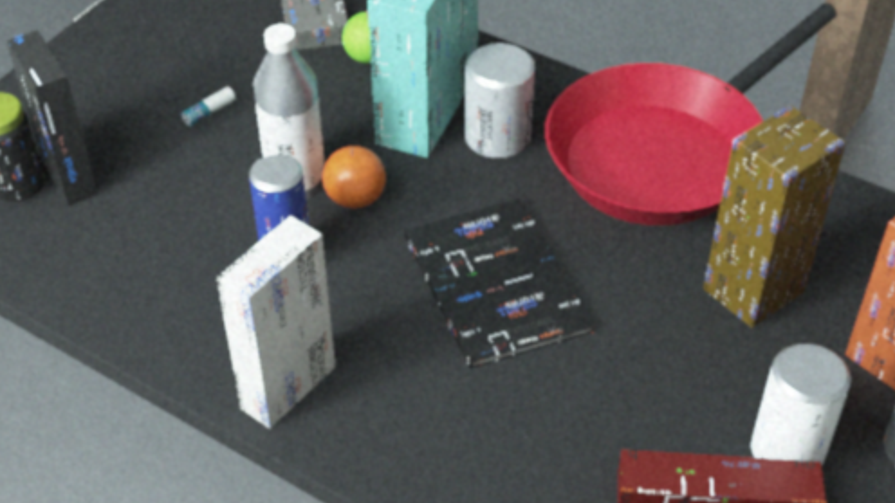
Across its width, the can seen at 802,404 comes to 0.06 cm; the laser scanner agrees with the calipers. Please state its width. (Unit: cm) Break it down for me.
0.06 cm can't be right, so I'll go by the picture.
Distance from the camera ≈ 122.9 cm
Edge pixels: (764, 395), (837, 415)
Size in pixels = √((837 - 764)² + (415 - 395)²) = 76 px
Focal length ≈ 1420 px
Actual size = distance from the camera · size in pixels / focal length = 122.9 · 76 / 1420 = 6.6 cm
